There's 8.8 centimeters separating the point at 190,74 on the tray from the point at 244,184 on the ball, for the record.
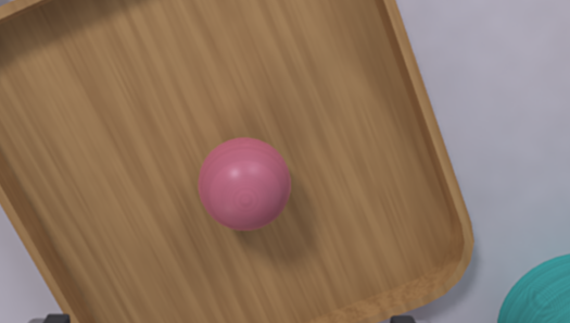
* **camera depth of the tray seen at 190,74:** 35.4 centimeters.
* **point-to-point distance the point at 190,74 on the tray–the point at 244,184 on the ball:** 8.8 centimeters.
